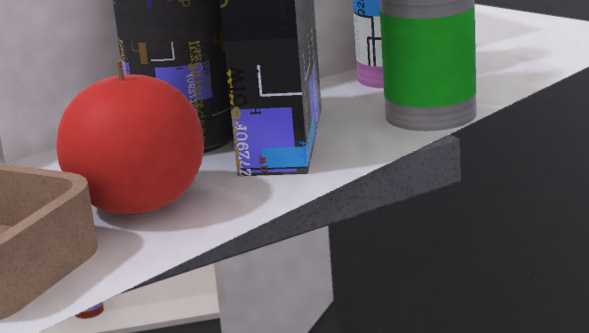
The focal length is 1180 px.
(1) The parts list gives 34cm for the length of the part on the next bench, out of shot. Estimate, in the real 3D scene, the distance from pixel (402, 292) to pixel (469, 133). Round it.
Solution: 83cm
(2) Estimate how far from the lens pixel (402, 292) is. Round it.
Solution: 221cm
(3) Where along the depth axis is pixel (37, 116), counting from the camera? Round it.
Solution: 70cm
